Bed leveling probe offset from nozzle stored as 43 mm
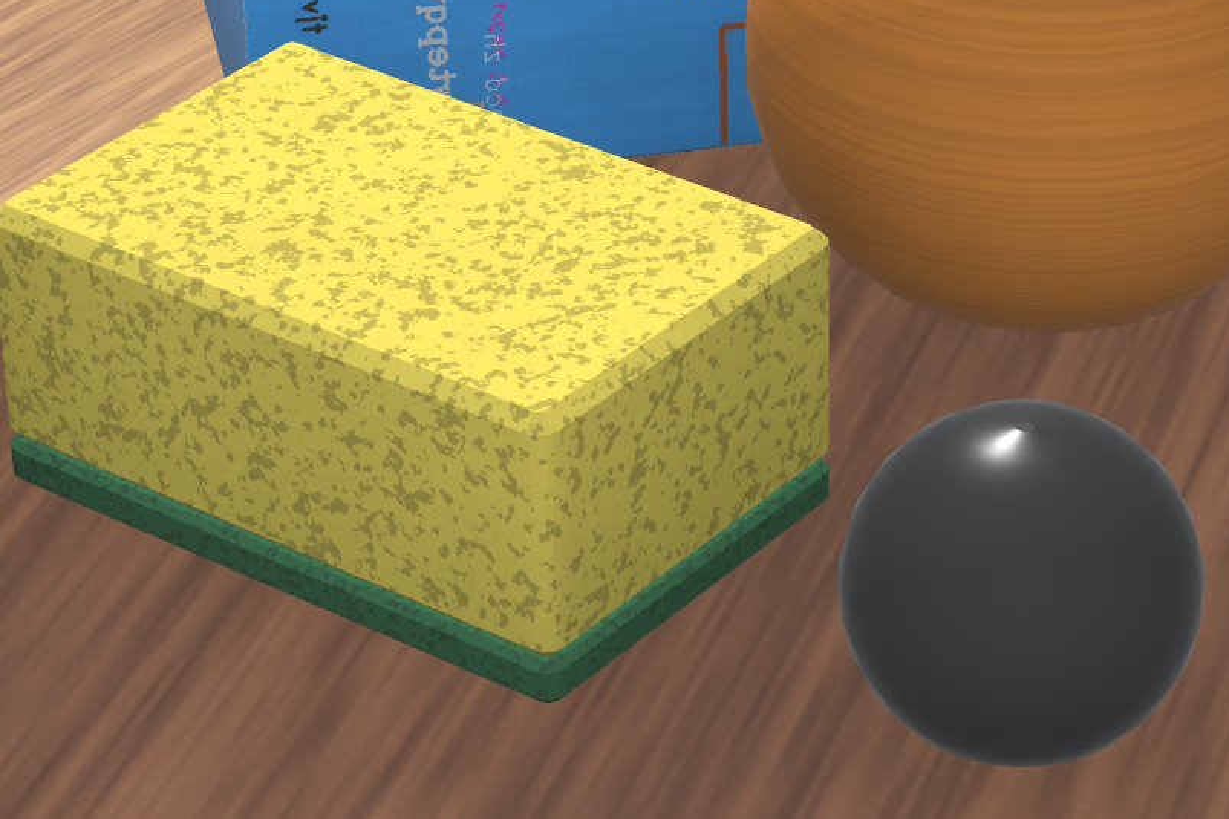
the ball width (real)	42 mm
